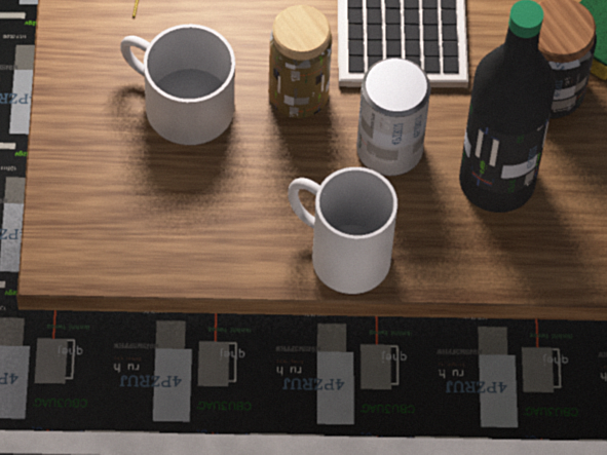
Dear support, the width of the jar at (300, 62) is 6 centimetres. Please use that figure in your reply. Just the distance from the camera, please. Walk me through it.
Actual span = 6.0 cm (as stated)
Opposite edges: (269, 59), (330, 63)
Apparent span = √((330 − 269)² + (63 − 59)²) = 61 px
Focal length ≈ 2690 px
Depth = focal length × actual span ÷ apparent span = 2690 × 6.0 ÷ 61 = 264.6 cm
